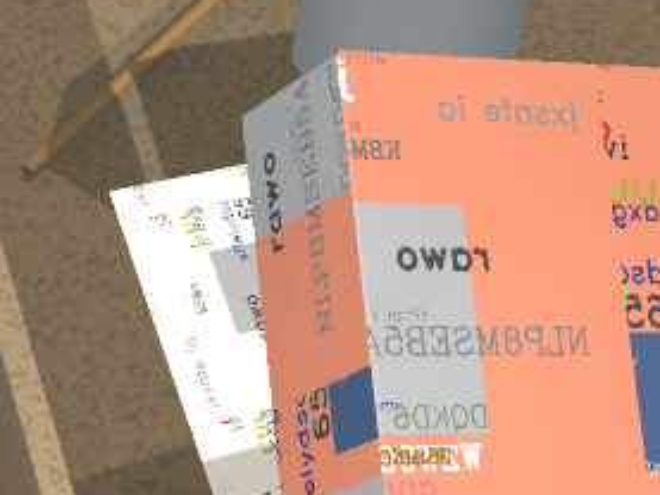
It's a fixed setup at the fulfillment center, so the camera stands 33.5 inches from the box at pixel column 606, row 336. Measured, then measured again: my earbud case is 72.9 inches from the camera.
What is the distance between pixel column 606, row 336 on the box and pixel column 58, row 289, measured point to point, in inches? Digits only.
12.5

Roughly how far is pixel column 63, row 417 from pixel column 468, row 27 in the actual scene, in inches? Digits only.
8.3

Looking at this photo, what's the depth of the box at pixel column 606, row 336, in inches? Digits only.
33.5

